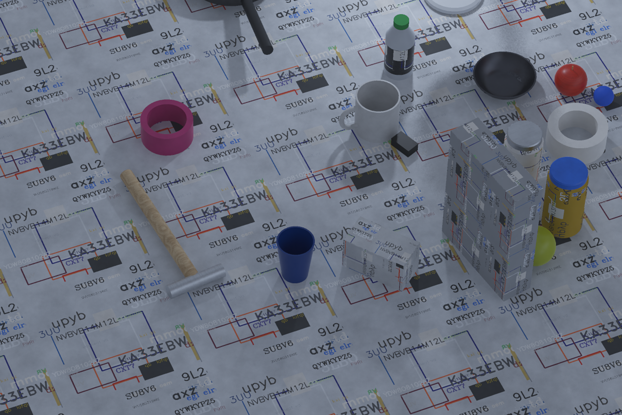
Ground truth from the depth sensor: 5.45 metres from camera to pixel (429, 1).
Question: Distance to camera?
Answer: 5.45 metres.

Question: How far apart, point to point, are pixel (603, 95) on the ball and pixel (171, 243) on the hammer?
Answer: 0.9 metres.

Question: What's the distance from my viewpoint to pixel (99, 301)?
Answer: 4.97 metres.

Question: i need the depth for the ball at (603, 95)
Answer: 5.27 metres.

